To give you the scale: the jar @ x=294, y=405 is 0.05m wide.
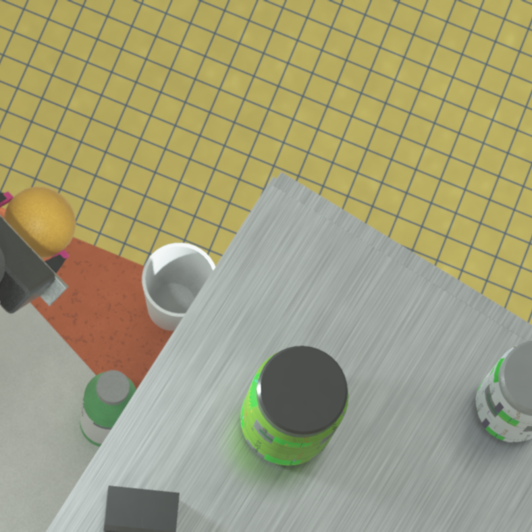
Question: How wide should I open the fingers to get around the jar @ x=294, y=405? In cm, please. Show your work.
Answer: Physical span = 5.0 cm (as stated)
No estimate is needed, so the answer is 5.0 cm.
